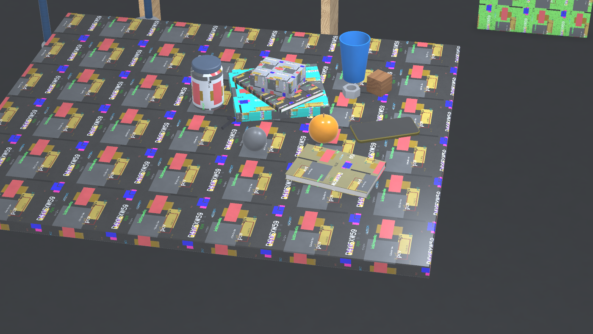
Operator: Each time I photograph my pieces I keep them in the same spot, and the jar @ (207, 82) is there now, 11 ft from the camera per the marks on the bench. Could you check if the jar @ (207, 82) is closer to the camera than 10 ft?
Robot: No.
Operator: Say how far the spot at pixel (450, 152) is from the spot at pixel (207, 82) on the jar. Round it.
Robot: 7 ft.
